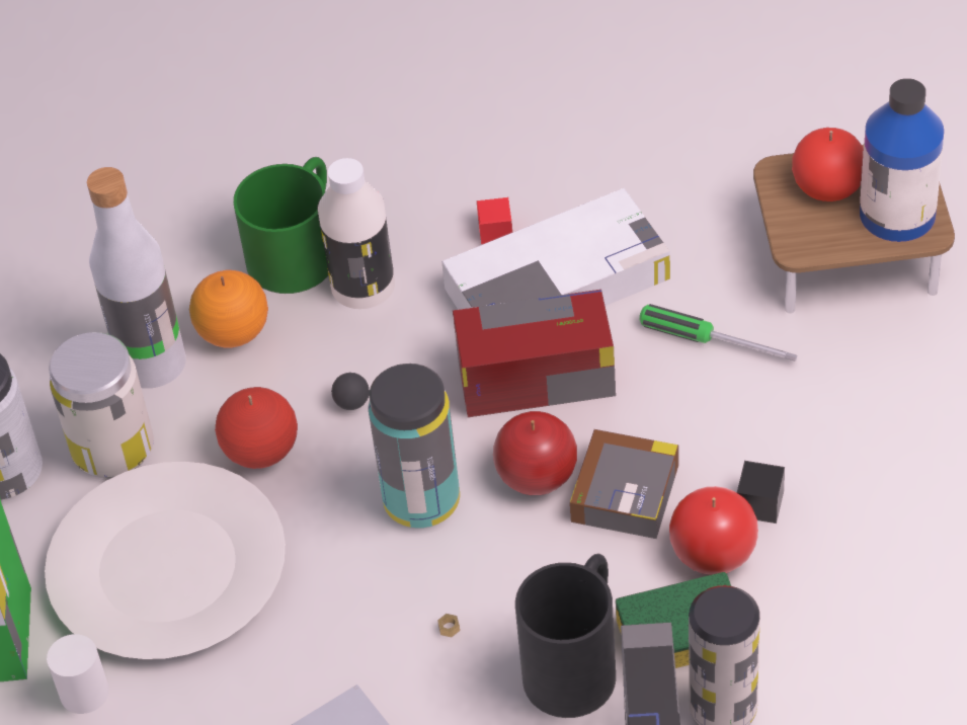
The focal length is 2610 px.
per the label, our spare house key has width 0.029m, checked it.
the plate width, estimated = 0.2m
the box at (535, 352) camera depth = 2.2m
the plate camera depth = 2.1m
